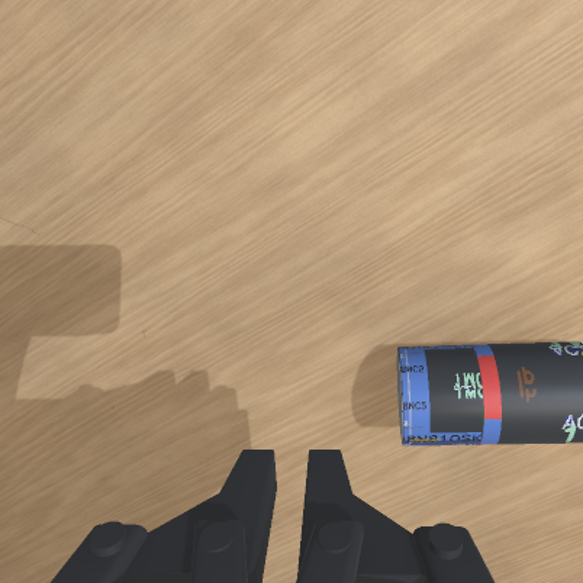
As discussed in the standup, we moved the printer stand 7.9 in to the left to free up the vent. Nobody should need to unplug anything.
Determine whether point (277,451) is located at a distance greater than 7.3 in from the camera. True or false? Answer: true
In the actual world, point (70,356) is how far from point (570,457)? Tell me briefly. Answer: My estimate is 7.8 in.
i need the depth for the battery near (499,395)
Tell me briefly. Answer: 6.3 in from the camera.
